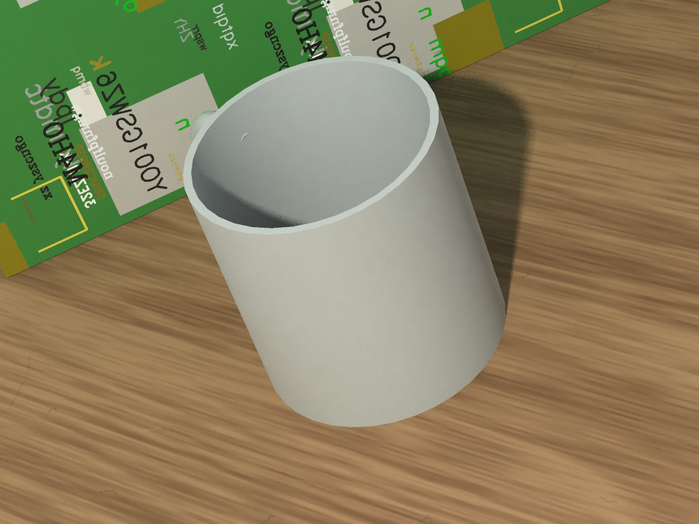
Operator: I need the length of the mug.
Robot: About 13.1 centimeters.
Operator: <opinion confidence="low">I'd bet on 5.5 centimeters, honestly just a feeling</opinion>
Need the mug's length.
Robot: Somewhere around 13.1 centimeters.
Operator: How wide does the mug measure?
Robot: Roughly 8.9 centimeters.
